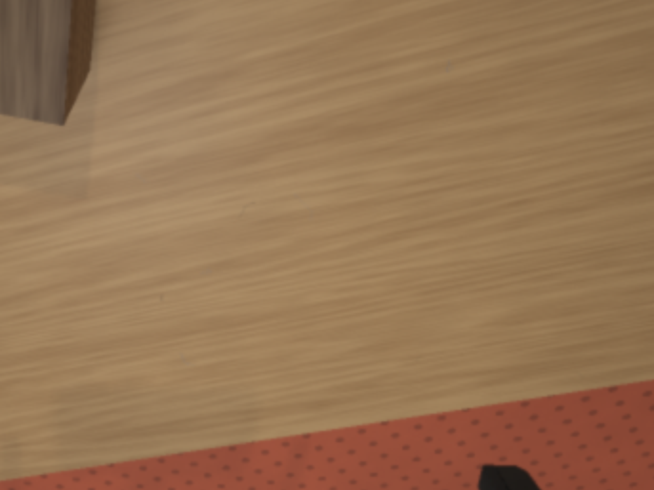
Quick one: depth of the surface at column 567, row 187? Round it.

19 centimeters

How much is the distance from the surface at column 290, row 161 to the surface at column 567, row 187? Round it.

8 centimeters

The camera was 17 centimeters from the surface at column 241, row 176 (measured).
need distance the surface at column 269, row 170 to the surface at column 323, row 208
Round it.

2 centimeters

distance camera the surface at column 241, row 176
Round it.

17 centimeters

